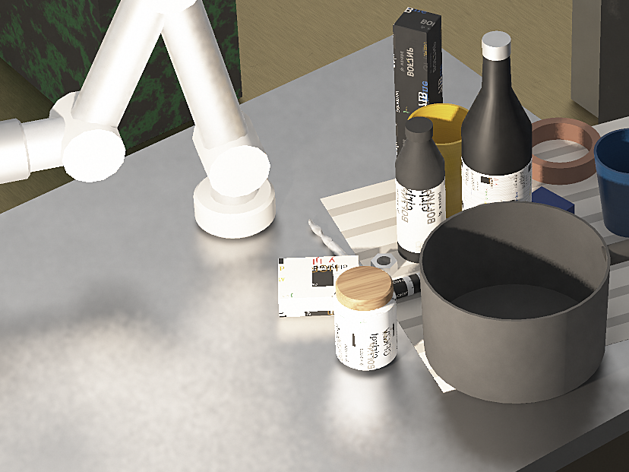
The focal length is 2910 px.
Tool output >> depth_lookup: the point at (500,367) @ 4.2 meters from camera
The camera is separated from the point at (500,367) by 4.2 meters.
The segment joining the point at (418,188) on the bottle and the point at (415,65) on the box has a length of 0.25 meters.
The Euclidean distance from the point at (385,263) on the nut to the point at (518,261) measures 0.22 meters.
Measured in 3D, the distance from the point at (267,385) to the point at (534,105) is 2.84 meters.
